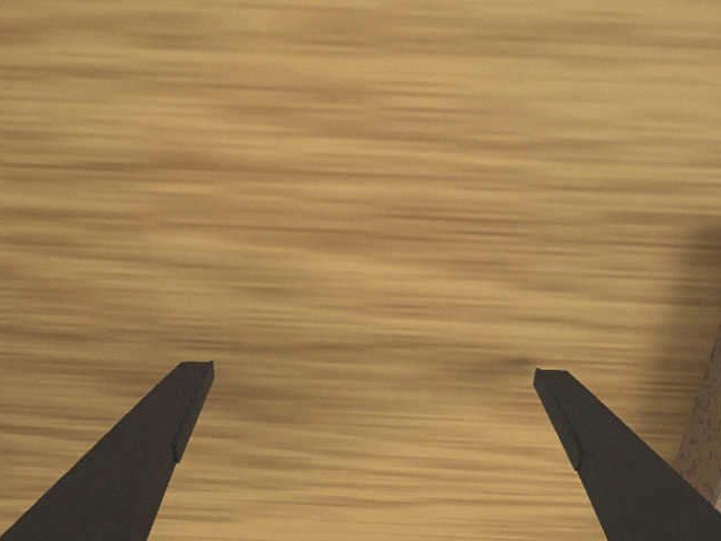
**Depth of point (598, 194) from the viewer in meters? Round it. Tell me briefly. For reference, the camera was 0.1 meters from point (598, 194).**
According to the information above, 0.1 meters.

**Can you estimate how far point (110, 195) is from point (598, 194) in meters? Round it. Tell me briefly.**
Straight line: 0.09 meters.

